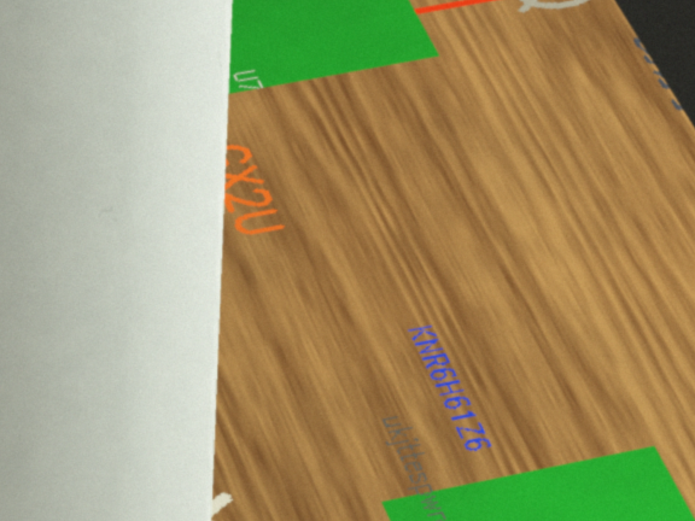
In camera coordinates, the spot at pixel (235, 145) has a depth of 1258 millimetres.
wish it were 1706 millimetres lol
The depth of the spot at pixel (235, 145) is 1258 millimetres.
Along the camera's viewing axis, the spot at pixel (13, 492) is 422 millimetres out.
